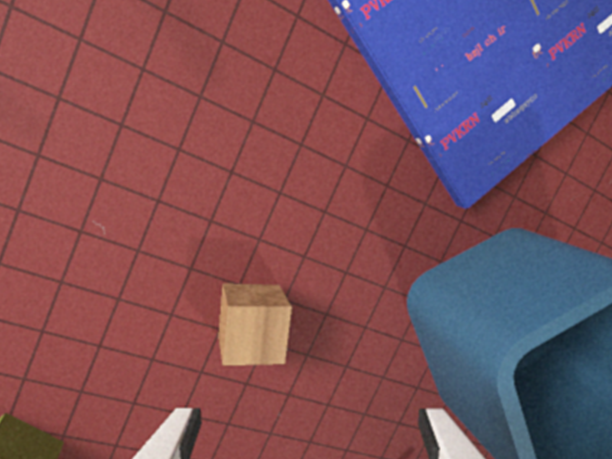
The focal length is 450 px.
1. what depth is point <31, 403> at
20.4 cm
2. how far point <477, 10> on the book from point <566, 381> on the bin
20.3 cm
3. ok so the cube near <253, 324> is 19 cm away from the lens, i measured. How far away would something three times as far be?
57 cm
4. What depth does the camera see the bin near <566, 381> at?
24.6 cm
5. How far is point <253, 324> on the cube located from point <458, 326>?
8.9 cm
